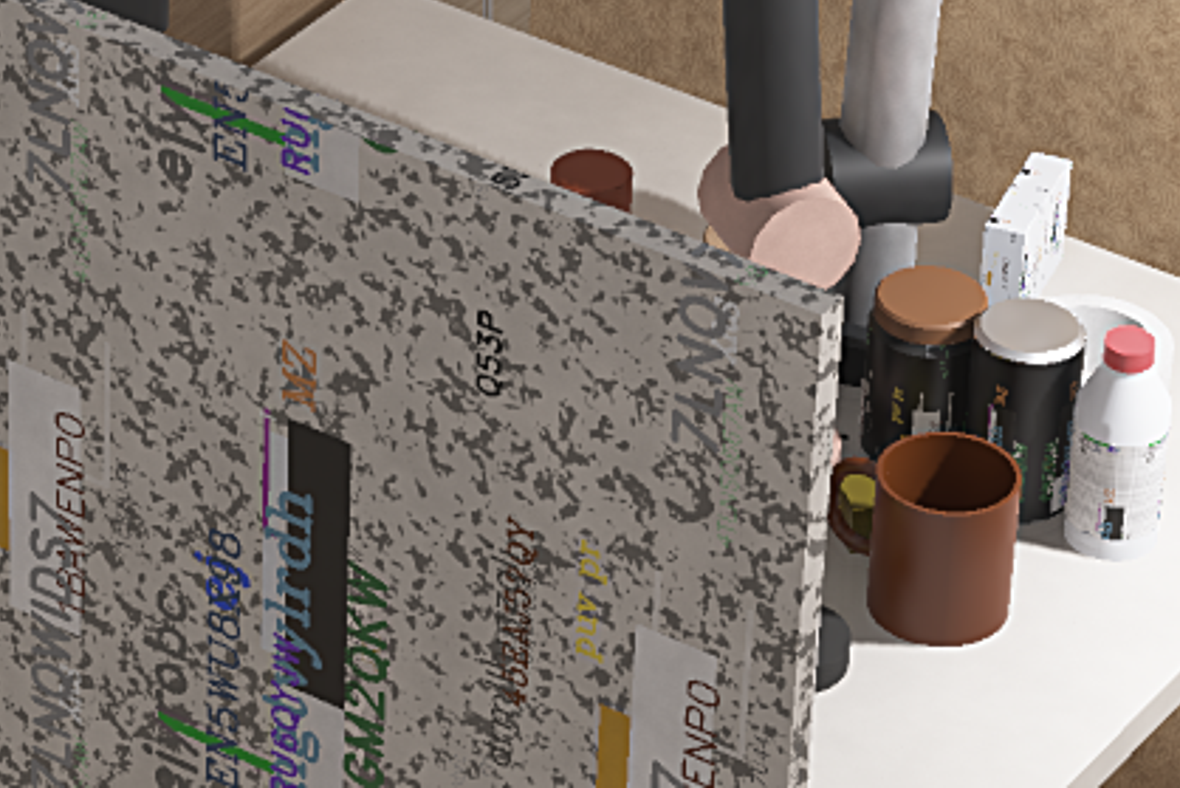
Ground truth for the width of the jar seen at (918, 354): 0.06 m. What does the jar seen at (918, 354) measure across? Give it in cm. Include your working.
True size = 6.0 cm (your figure)
There's nothing to calculate: the width is 6.0 cm.
